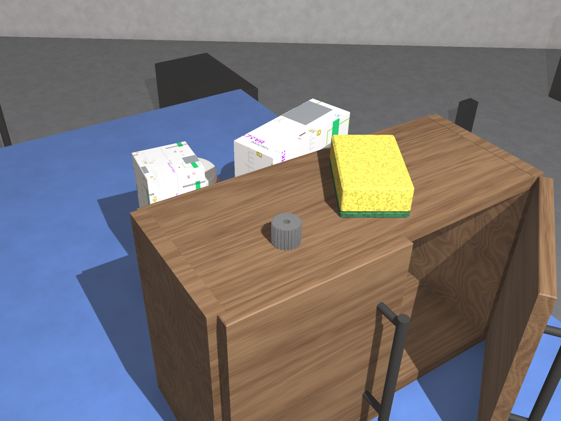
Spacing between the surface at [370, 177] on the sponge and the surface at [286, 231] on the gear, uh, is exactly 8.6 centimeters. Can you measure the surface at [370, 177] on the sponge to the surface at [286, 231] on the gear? 8.6 centimeters
